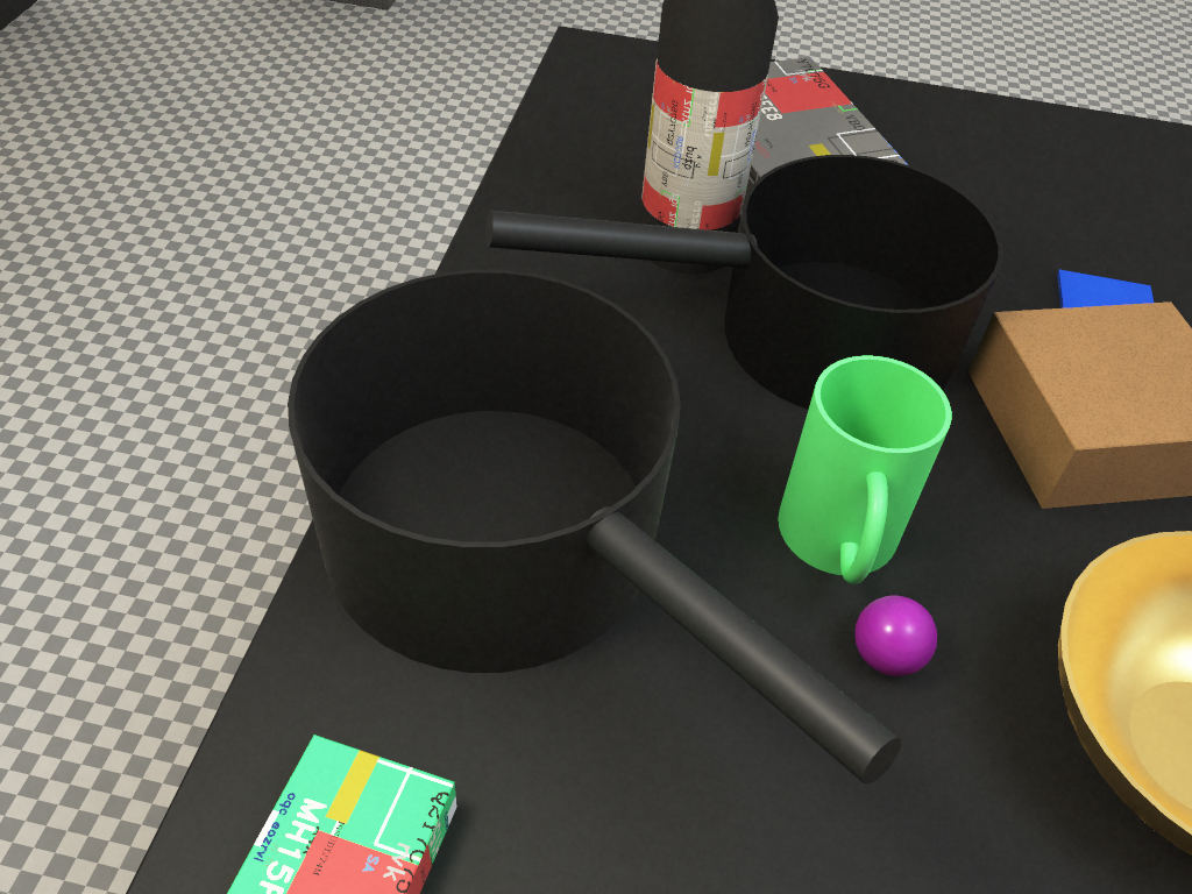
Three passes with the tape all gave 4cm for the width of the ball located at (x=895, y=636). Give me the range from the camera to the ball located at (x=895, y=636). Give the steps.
True size = 4.0 cm (your figure)
Edges: (867, 606), (924, 664)
Size in the image = √((924 - 867)² + (664 - 606)²) = 81 px
Focal length ≈ 1090 px
Depth = focal length · true size / size in the image = 1090 · 4.0 / 81 = 53.8 cm
